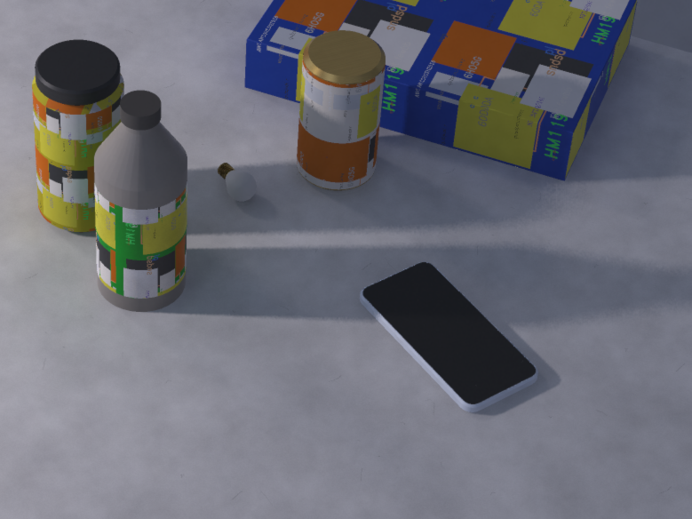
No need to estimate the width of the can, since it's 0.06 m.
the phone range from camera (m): 1.53
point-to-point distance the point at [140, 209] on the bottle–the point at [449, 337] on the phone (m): 0.24
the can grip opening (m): 0.06
